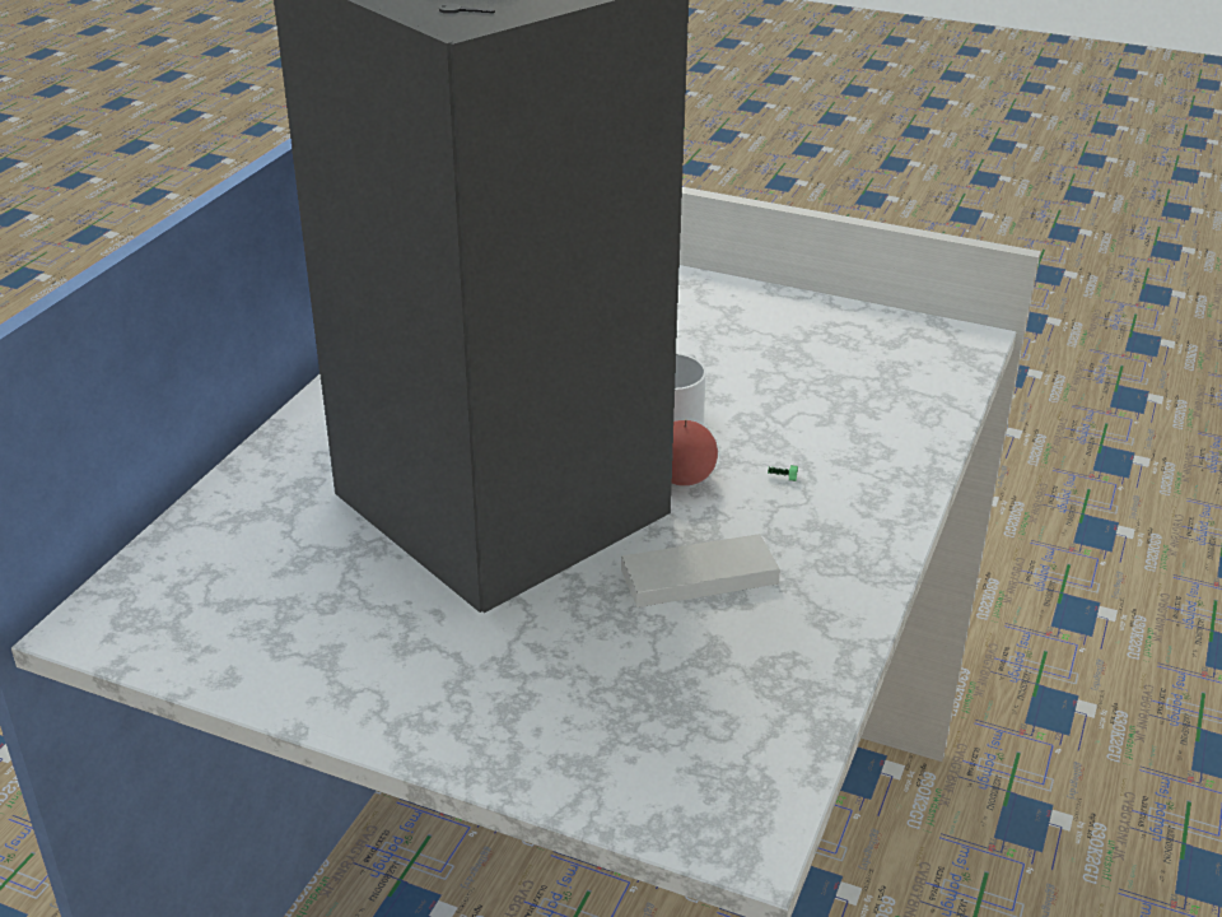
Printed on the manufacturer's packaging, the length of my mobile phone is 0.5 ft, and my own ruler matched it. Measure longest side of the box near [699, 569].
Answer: Around 0.5 ft, longest side.
